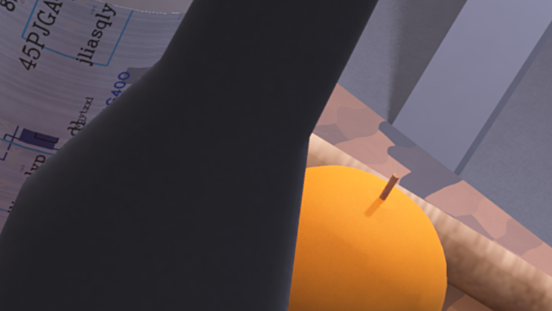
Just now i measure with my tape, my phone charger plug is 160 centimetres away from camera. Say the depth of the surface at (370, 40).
About 231.7 centimetres.
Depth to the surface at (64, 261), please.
About 25.9 centimetres.
